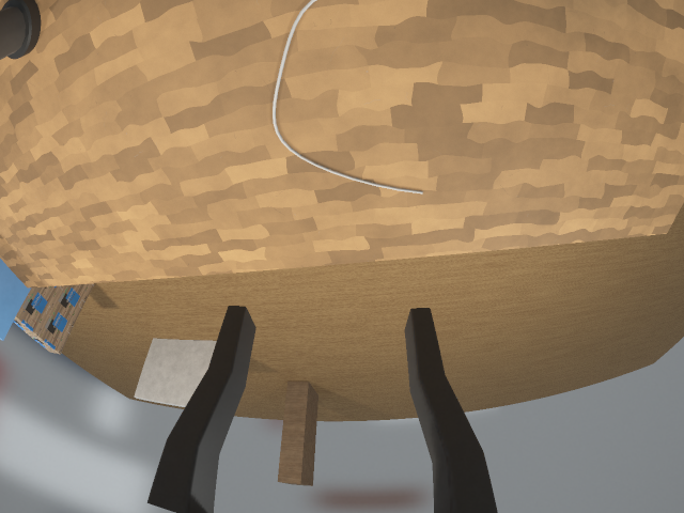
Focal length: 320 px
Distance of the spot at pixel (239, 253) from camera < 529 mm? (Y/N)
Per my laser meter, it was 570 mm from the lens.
N
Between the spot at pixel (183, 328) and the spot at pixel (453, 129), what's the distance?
2729 mm
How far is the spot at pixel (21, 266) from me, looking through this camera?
645 mm
